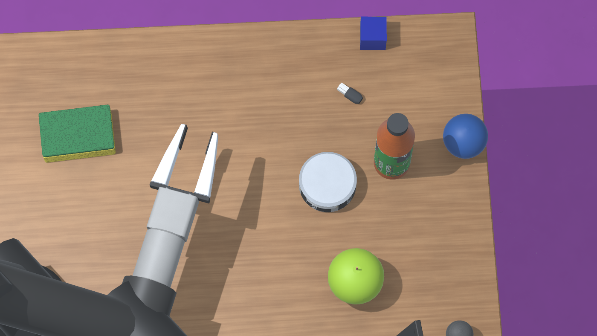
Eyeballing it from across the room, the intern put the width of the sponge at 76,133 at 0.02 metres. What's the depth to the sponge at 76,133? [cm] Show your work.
Physical span ≈ 7.4 cm
Endpoints: (73, 109), (79, 158)
Span in pixels = √((79 - 73)² + (158 - 109)²) = 49 px
Focal length ≈ 2020 px
Distance from the camera = focal length · physical span / span in pixels = 2020 · 7.4 / 49 = 305.1 cm
